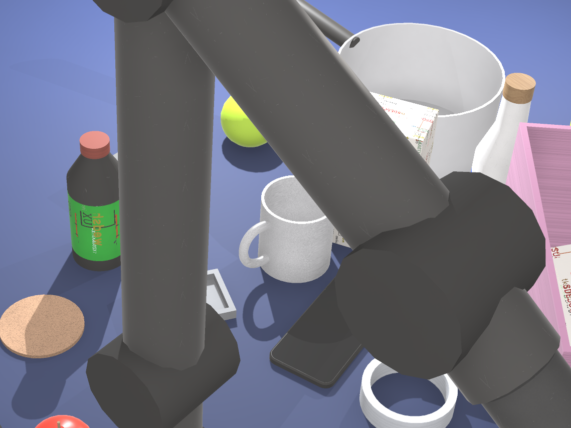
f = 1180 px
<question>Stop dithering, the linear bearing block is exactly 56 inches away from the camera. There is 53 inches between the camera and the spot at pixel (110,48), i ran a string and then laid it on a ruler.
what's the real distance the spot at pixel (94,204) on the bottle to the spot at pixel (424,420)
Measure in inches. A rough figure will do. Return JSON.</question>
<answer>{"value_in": 13}</answer>
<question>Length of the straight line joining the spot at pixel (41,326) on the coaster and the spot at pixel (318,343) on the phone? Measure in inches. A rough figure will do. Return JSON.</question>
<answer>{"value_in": 9}</answer>
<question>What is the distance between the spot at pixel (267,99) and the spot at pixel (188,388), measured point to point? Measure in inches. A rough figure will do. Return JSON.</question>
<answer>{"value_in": 11}</answer>
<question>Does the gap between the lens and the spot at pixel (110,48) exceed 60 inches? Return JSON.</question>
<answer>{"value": false}</answer>
